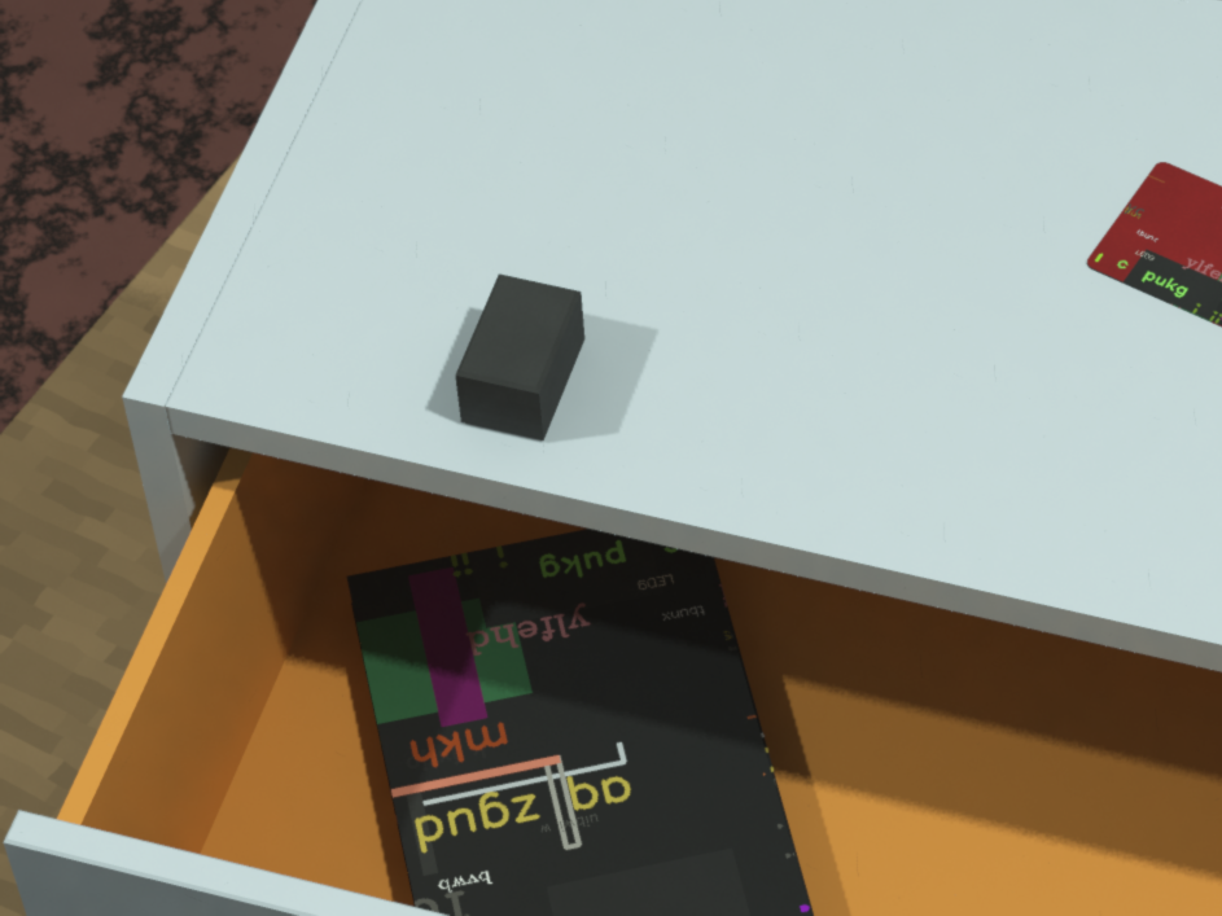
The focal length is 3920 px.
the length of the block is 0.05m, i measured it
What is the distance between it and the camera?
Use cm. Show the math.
Real size = 5.0 cm (given)
Edge pixels: (491, 428), (549, 285)
Apparent size = sqrt((549 - 491)^2 + (428 - 285)^2) = 154 px
Depth = focal length * real size / apparent size = 3920 * 5.0 / 154 = 127.3 cm
